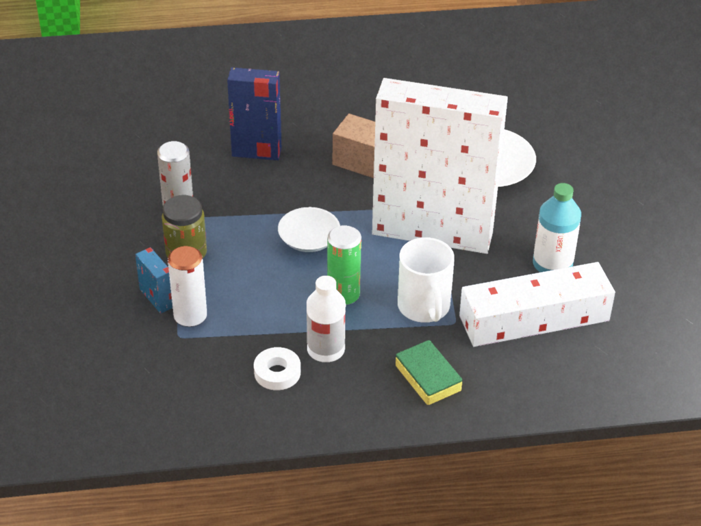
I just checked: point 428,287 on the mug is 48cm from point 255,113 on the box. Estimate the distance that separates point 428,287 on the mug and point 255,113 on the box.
48cm

